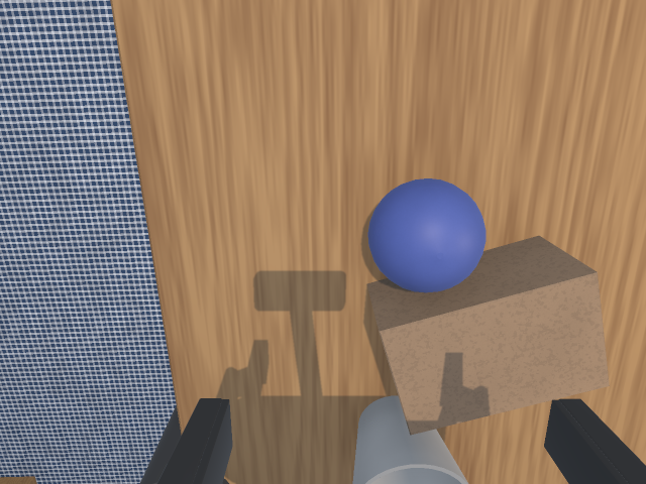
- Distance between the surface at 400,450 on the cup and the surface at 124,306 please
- 1.034 metres
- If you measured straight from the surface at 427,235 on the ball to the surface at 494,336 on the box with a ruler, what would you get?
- 0.077 metres
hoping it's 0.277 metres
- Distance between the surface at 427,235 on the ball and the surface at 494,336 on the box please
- 0.077 metres
